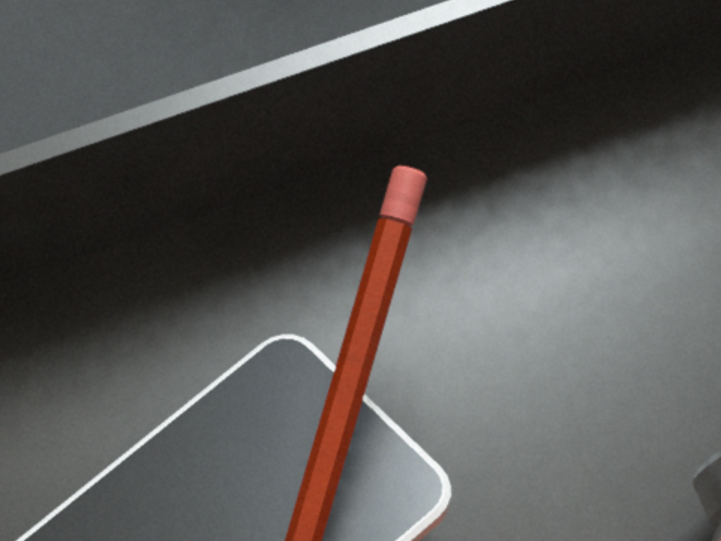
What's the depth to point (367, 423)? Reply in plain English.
Point (367, 423) sits 19.2 inches from the camera.
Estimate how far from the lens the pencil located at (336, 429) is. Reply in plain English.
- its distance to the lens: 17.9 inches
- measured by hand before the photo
The pencil located at (336, 429) is at a depth of 17.9 inches.
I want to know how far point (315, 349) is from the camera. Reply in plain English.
The distance between the lens and point (315, 349) is 19.7 inches.
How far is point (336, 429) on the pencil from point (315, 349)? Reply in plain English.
Point (336, 429) on the pencil and point (315, 349) are 2 inches apart.
